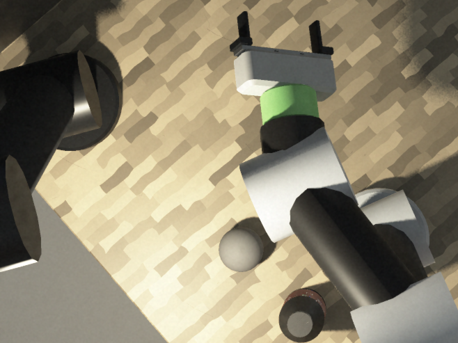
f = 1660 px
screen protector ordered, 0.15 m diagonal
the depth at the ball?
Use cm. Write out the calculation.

Real span ≈ 5.6 cm
Endpoints: (220, 242), (262, 256)
Apparent span = √((262 - 220)² + (256 - 242)²) = 44 px
Distance from the camera = focal length · real span / apparent span = 1660 · 5.6 / 44 = 211.3 cm
